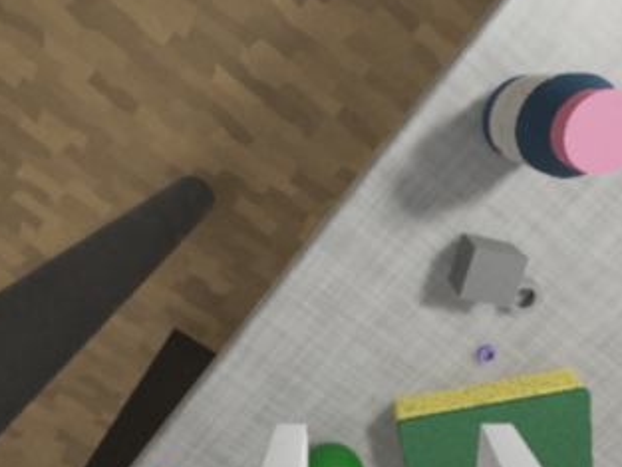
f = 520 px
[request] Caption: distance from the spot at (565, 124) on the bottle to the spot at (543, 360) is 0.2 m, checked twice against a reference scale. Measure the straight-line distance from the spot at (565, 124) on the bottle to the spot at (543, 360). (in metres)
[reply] 0.2
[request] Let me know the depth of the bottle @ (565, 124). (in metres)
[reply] 0.21
